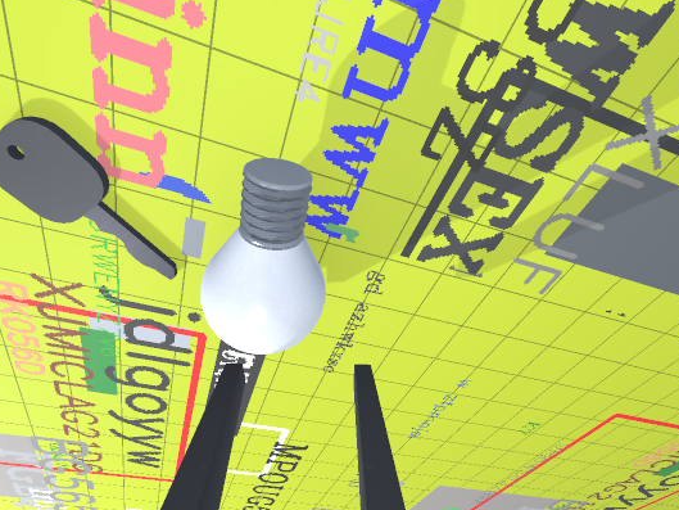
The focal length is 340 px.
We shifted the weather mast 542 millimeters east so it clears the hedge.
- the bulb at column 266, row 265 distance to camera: 84 millimeters
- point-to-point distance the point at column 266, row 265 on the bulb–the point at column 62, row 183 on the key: 65 millimeters
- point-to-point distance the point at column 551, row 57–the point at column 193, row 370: 167 millimeters
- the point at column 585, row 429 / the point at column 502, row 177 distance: 180 millimeters
